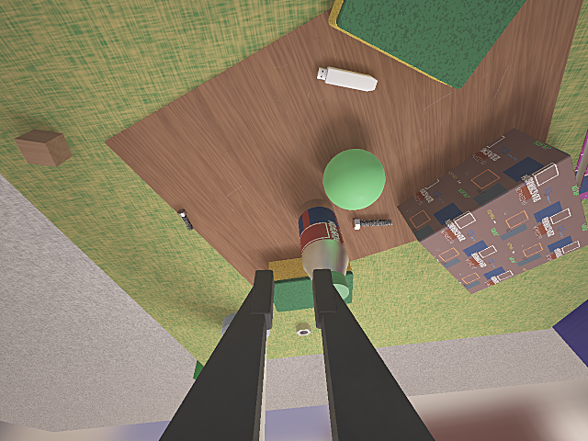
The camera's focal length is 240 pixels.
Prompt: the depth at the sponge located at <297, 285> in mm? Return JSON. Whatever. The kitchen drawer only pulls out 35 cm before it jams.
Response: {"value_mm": 313}

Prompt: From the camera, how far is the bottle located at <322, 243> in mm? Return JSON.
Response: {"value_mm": 220}

